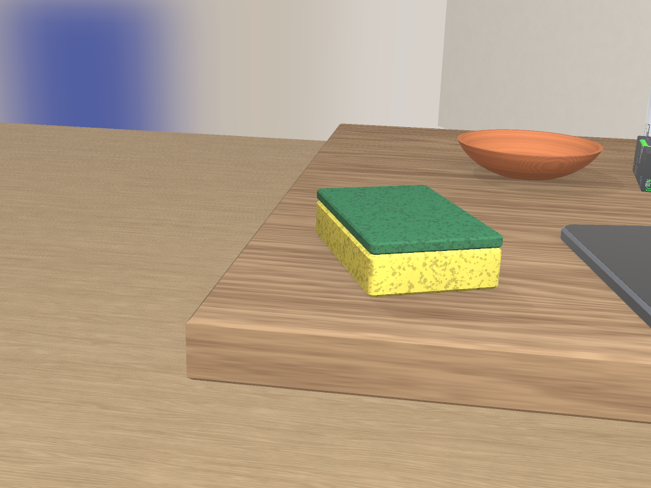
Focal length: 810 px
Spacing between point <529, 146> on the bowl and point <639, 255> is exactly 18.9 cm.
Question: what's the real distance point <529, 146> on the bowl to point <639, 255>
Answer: 18.9 cm

